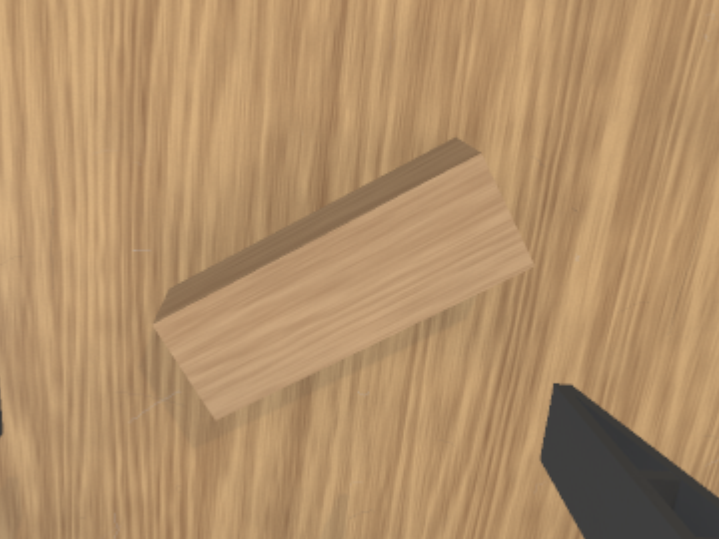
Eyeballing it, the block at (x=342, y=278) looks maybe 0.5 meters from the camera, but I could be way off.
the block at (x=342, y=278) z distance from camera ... 0.179 meters
